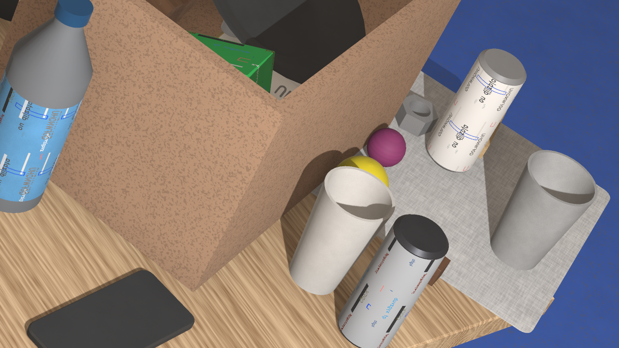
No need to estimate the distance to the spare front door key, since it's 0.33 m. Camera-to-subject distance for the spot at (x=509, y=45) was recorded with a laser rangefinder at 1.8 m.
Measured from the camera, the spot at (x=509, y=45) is 1.8 m away.
